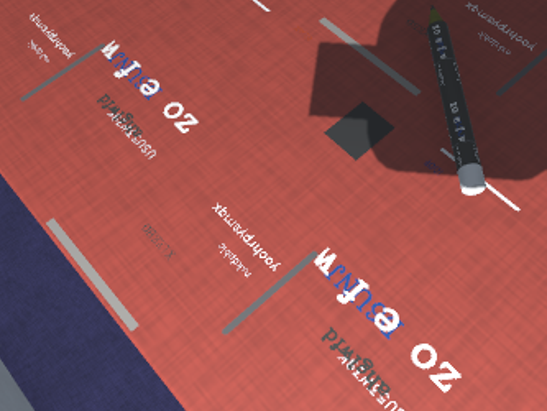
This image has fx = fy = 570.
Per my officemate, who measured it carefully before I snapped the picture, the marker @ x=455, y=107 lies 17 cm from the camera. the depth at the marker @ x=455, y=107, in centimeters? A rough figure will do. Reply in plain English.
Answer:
From what you told me, 17 cm.
